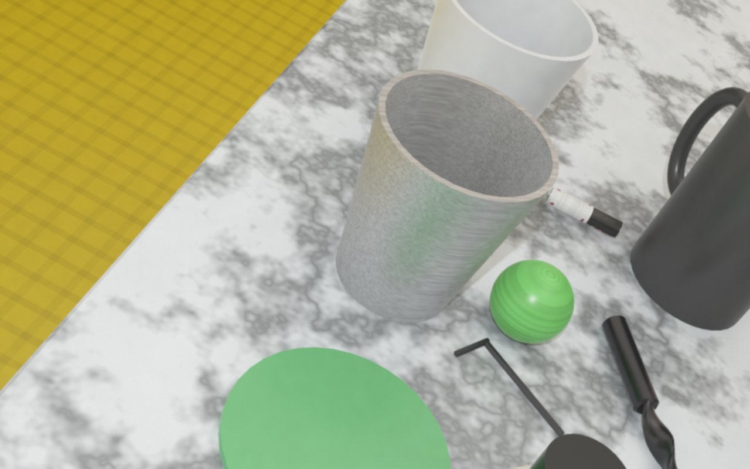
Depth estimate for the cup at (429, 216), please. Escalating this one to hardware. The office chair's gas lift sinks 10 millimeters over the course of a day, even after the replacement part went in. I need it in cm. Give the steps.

Real size ≈ 7.3 cm
Edges: (357, 178), (520, 222)
Apparent size = √((520 − 357)² + (222 − 178)²) = 169 px
Focal length ≈ 1040 px
Depth = focal length × real size / apparent size = 1040 × 7.3 / 169 = 44.9 cm
